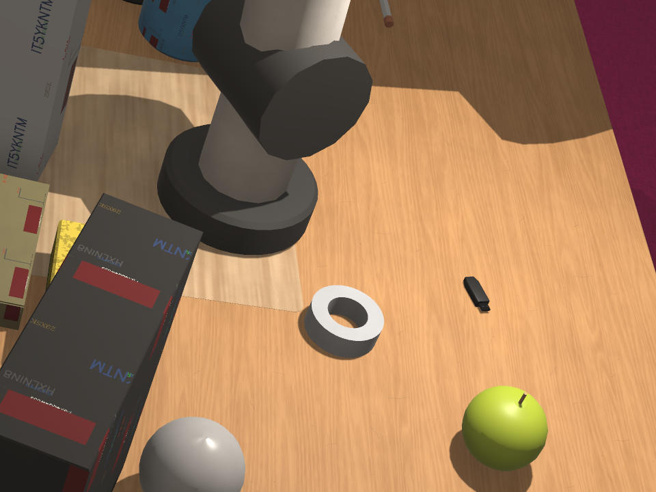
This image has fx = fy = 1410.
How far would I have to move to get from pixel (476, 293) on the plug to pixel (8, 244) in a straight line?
37.8 centimeters
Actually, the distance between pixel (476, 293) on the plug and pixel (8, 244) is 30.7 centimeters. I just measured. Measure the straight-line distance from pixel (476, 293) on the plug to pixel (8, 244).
30.7 centimeters
